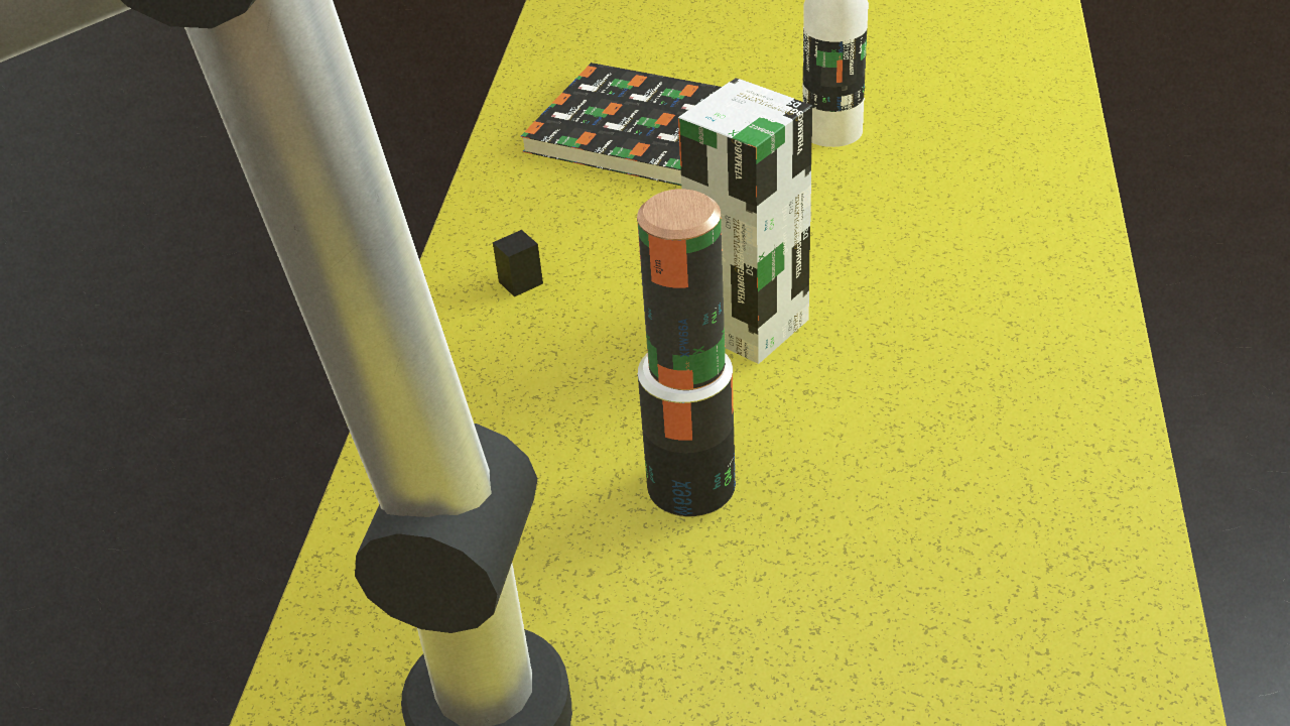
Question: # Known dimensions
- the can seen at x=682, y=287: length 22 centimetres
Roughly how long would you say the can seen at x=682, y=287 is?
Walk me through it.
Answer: Real size = 22.0 cm (as stated)
Answer: 22.0 cm
